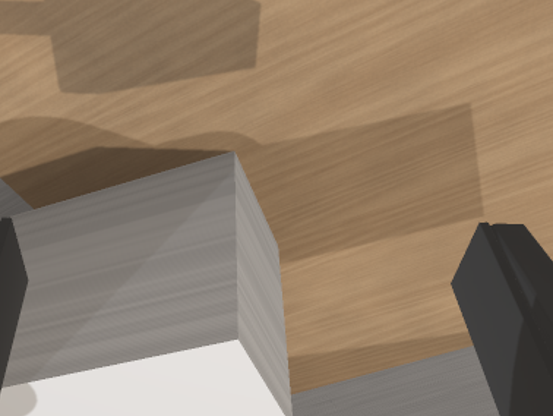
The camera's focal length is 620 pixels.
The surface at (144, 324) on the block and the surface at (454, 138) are 11.1 centimeters apart.
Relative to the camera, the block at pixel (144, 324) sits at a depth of 15.9 centimeters.
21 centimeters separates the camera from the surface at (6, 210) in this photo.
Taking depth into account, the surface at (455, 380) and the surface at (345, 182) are 14.1 centimeters apart.
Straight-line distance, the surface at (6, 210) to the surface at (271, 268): 9.5 centimeters.
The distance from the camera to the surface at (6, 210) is 21 centimeters.
